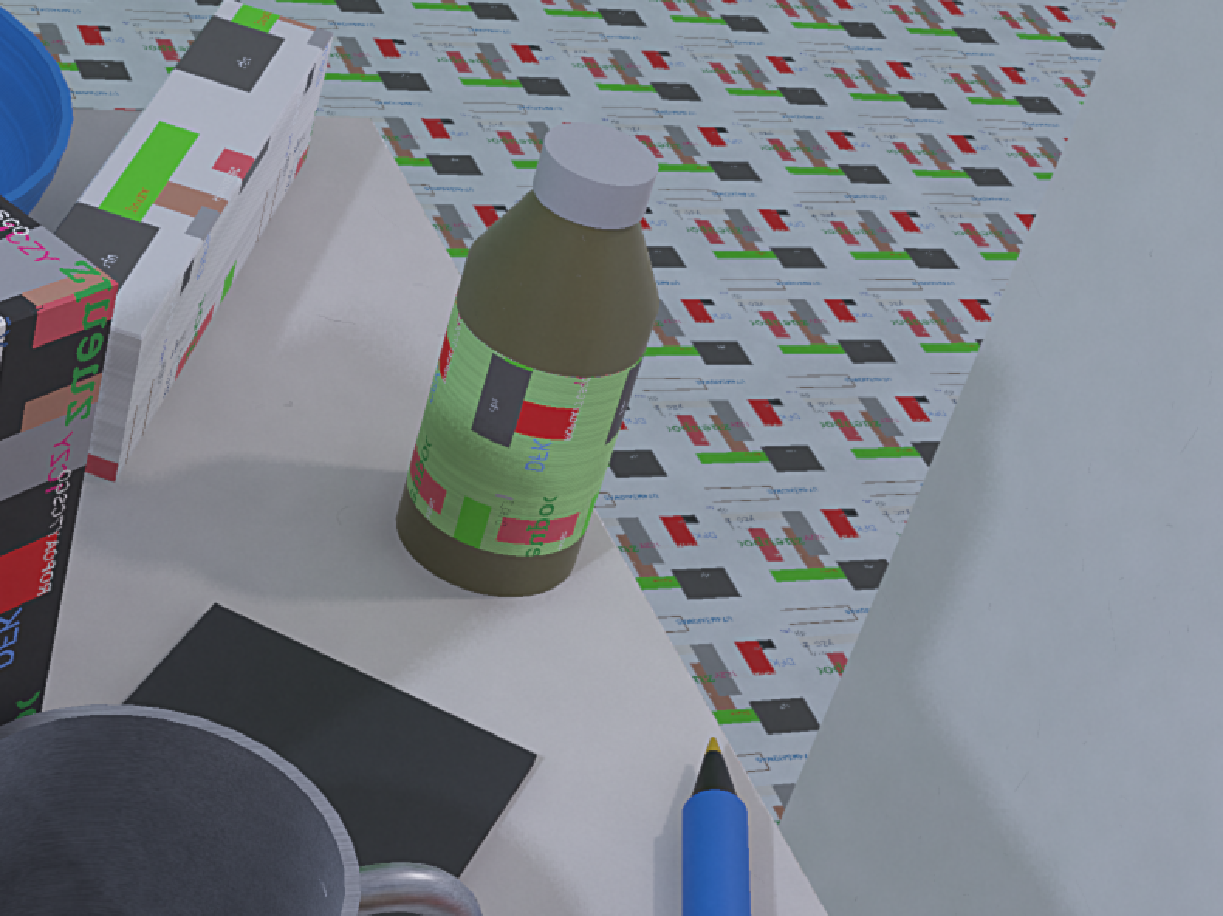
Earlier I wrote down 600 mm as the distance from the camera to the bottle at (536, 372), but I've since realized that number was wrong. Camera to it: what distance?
approximately 674 mm
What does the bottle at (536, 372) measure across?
approximately 51 mm
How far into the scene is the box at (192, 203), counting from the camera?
approximately 744 mm
